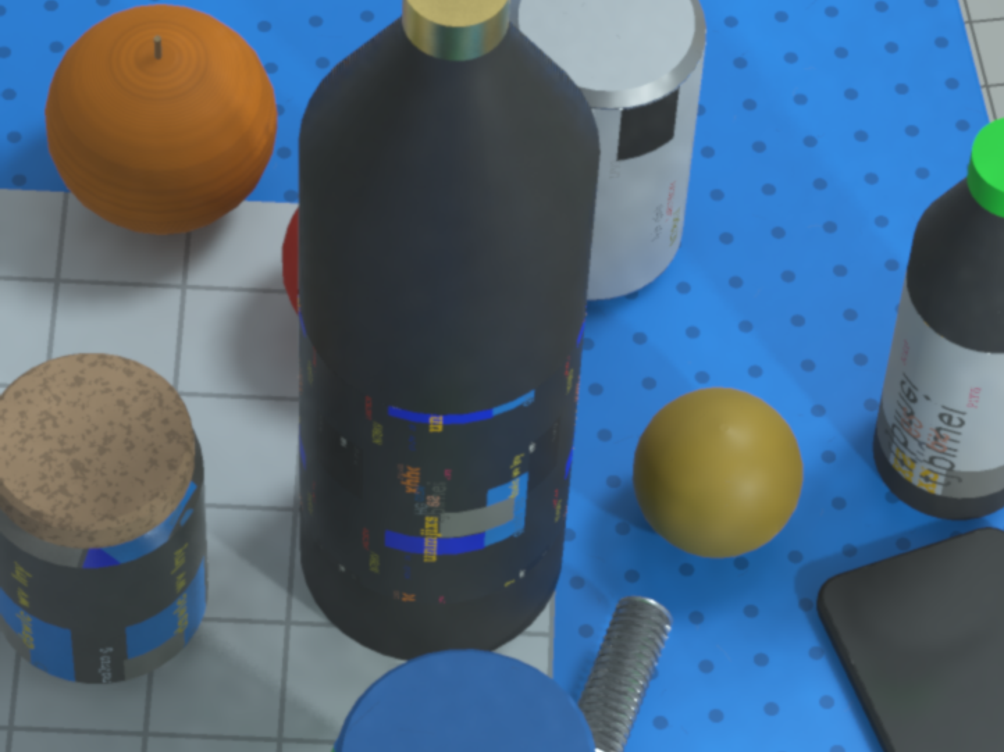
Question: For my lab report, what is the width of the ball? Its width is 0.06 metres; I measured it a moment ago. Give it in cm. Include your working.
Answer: Real size = 6.0 cm (your figure)
No estimate is needed, so the answer is 6.0 cm.
